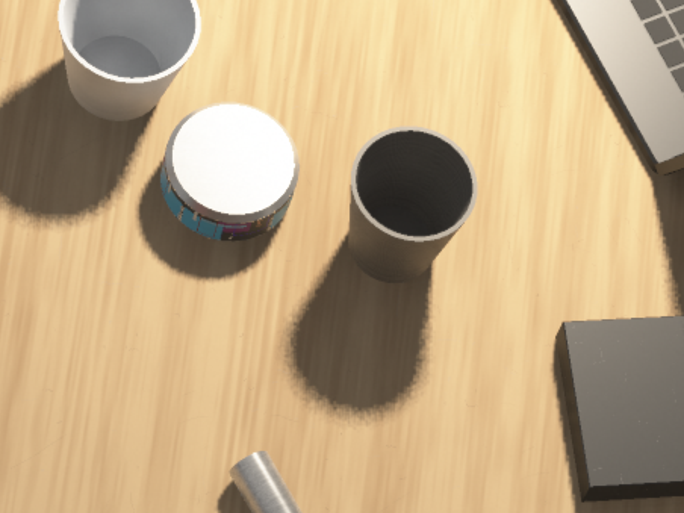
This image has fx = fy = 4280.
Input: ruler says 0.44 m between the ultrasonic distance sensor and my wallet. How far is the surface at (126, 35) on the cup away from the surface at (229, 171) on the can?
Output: 0.13 m
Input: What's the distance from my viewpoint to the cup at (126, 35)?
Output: 2.75 m
